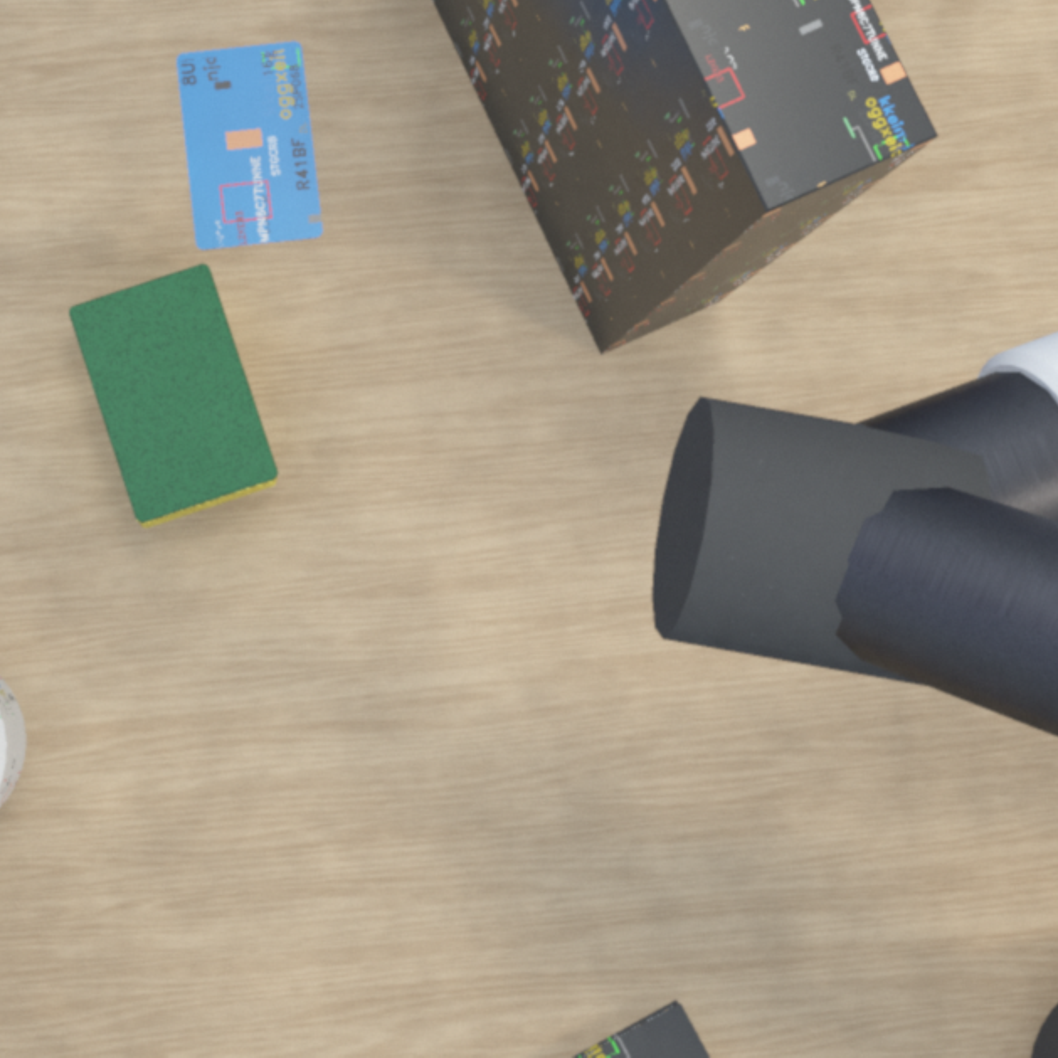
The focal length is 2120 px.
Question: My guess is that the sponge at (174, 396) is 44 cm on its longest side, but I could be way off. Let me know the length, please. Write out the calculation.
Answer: Depth ≈ 85.2 cm
Endpoints: (136, 284), (210, 504)
Apparent size = √((210 - 136)² + (504 - 284)²) = 232 px
Real size = depth · apparent size / focal length = 85.2 · 232 / 2120 = 9.3 cm
